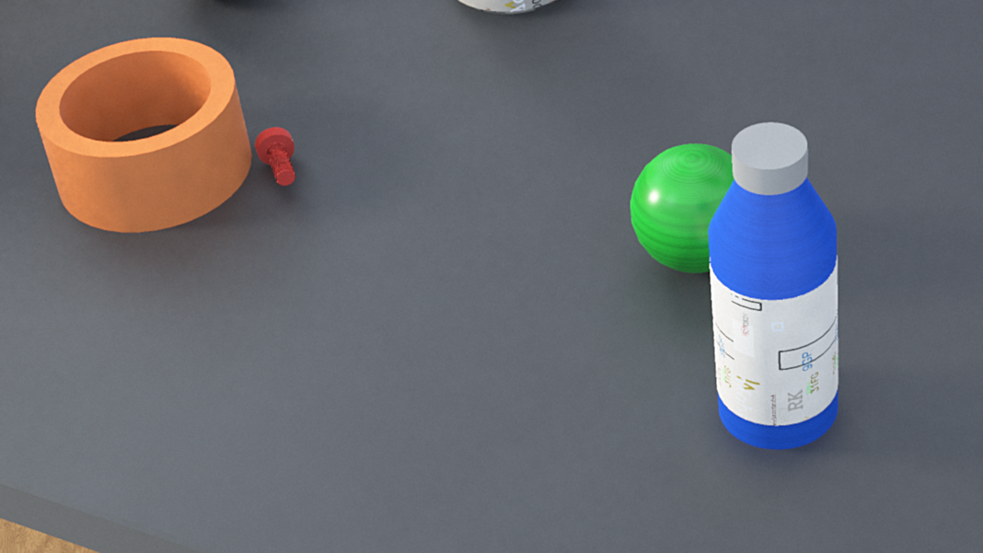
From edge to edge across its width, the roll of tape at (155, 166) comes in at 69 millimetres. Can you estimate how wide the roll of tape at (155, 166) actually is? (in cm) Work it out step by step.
Actual size = 6.9 cm (from the question)
So the width is 6.9 cm.
